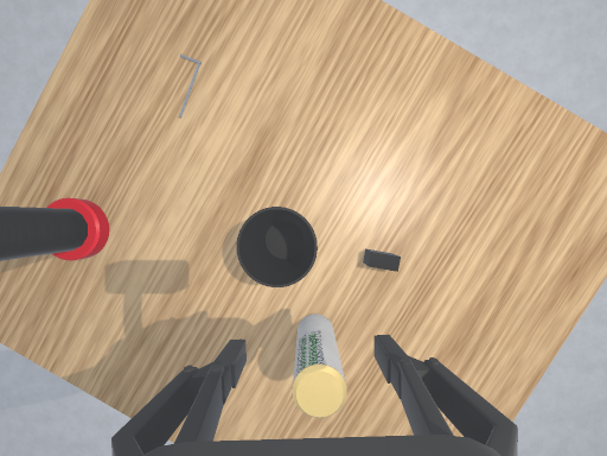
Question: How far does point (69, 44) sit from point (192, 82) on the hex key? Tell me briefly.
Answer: About 19.1 centimetres.

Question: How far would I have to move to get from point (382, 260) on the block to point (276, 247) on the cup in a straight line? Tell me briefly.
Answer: Roughly 14.9 centimetres in a straight line.

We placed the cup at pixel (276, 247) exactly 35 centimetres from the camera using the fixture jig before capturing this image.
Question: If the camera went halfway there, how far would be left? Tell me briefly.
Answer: Going by the figure you gave, it's 17.5 centimetres.

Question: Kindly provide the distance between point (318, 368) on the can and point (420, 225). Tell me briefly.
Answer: Straight line: 23.8 centimetres.

